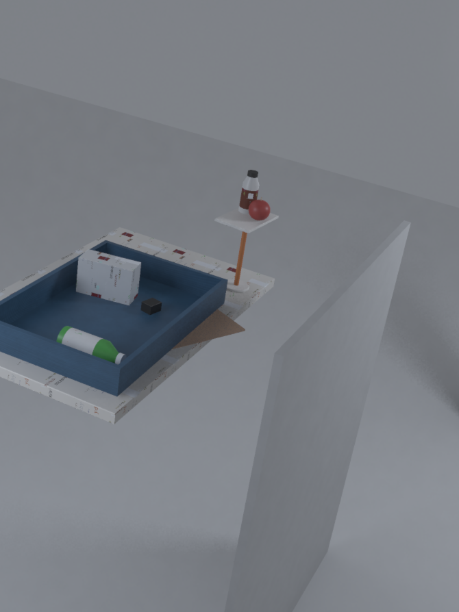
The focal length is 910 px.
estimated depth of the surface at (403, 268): 5.41 metres.
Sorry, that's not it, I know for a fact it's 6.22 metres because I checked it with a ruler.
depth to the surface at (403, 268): 6.22 metres.
